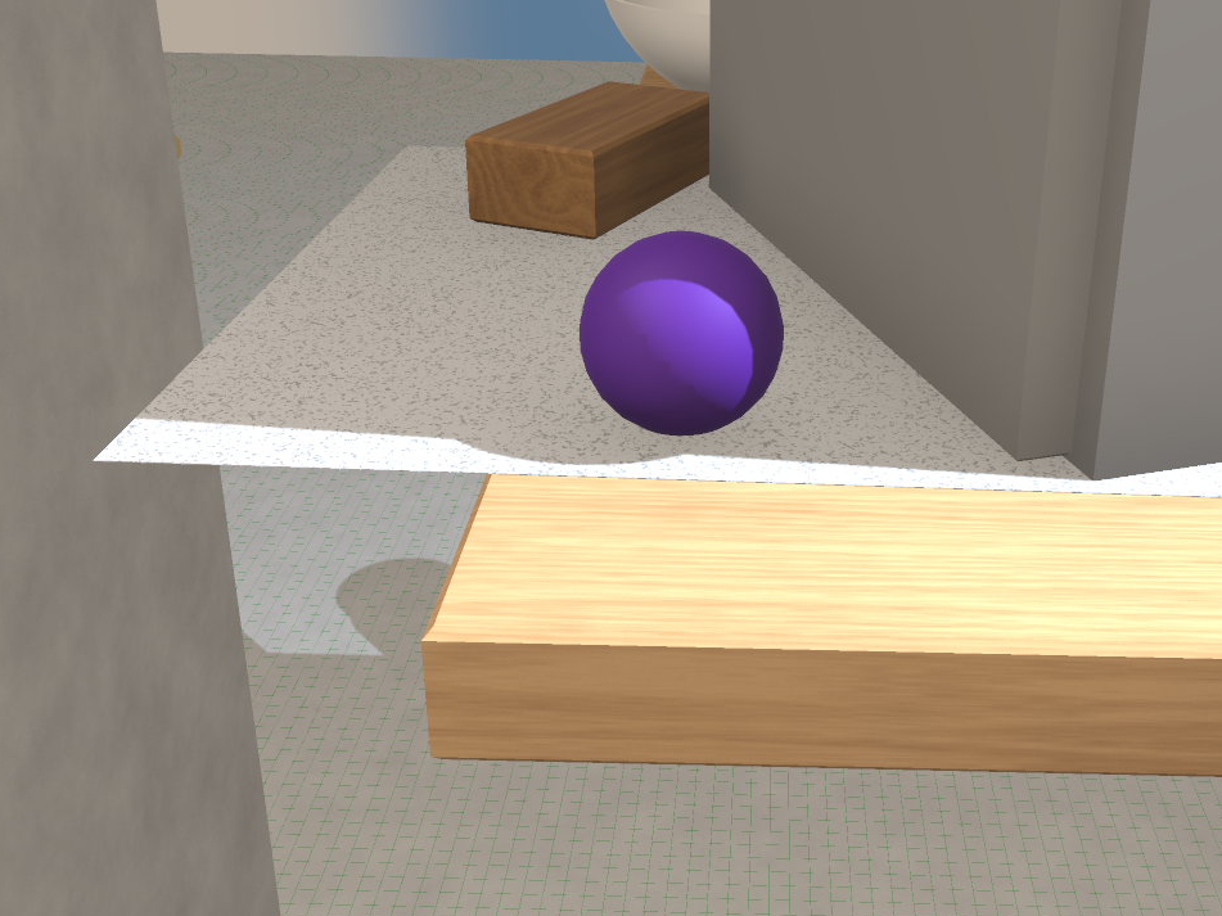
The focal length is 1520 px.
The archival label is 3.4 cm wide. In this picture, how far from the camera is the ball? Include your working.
Physical size: about 4.5 cm
Edge pixels: (580, 333), (783, 333)
Size in pixels = 783 - 580 = 203 px
Distance = focal length * physical size / size in pixels = 1520 * 4.5 / 203 = 33.7 cm
